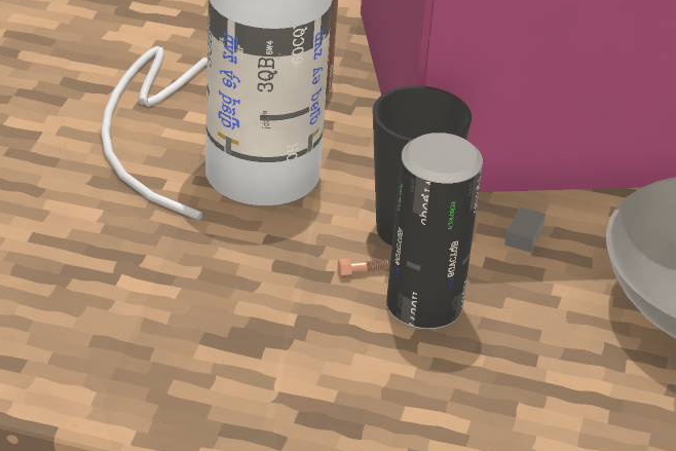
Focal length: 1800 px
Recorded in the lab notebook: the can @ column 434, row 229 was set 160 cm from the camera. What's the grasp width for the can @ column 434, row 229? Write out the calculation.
Depth = 160.0 cm (as stated)
Edge pixels: (394, 226), (472, 235)
Size in pixels = √((472 − 394)² + (235 − 226)²) = 79 px
Actual size = depth × size in pixels ÷ focal length = 160.0 × 79 ÷ 1800 = 7.0 cm
